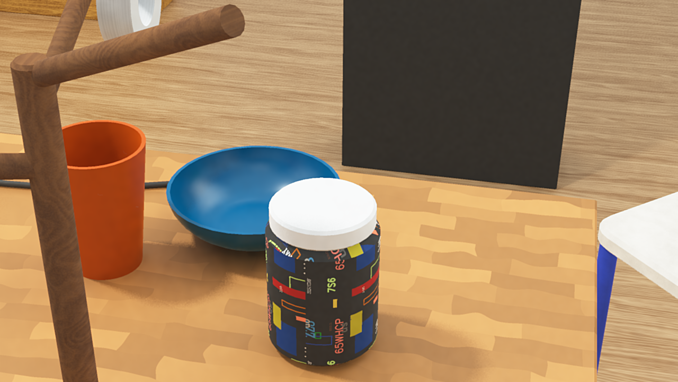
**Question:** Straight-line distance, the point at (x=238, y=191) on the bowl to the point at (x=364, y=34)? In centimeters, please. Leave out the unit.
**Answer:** 155.2

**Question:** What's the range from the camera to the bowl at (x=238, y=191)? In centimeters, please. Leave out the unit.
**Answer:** 88.7

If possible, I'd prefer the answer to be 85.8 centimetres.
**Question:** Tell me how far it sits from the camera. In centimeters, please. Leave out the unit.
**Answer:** 88.7

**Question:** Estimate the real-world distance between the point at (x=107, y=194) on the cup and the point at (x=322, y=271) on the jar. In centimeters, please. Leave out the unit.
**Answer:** 18.4

